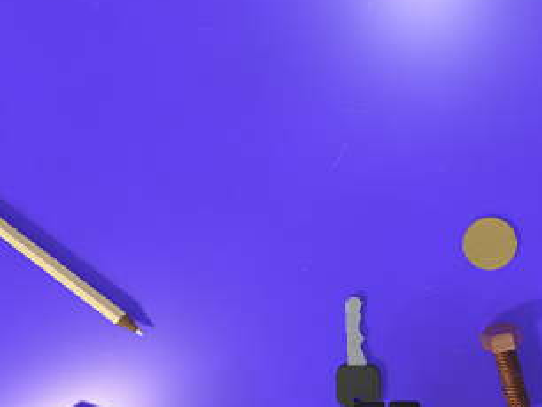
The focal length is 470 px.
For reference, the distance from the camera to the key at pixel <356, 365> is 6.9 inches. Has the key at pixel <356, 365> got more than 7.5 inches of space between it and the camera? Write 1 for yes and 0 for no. 0
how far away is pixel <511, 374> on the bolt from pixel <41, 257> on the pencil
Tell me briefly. 7.3 inches
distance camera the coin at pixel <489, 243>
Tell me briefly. 6.1 inches from the camera.
